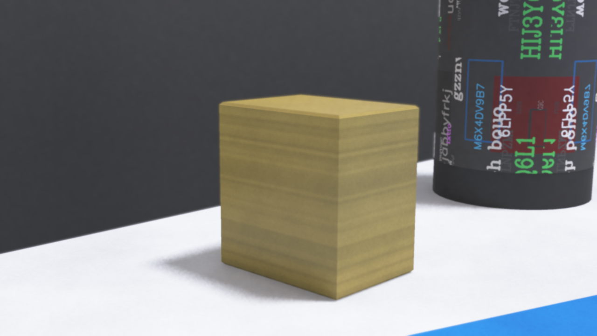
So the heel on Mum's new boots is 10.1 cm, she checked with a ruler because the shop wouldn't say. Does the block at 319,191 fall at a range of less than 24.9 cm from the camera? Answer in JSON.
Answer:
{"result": true}
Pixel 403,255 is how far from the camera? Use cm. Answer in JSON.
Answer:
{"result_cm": 23.4}
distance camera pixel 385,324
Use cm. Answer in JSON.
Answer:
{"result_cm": 19.8}
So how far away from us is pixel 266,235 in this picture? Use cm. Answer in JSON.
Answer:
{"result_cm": 23}
